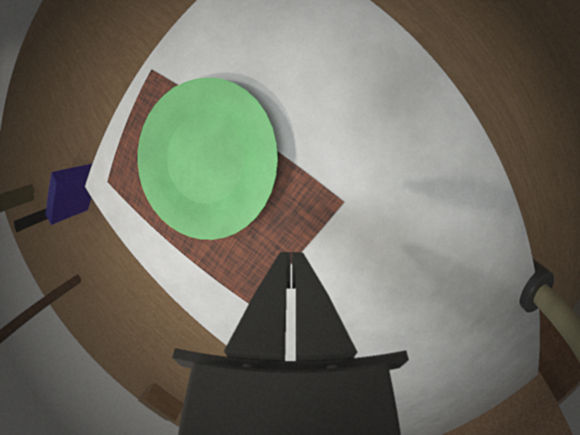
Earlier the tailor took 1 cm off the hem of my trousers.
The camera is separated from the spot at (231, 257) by 29 cm.
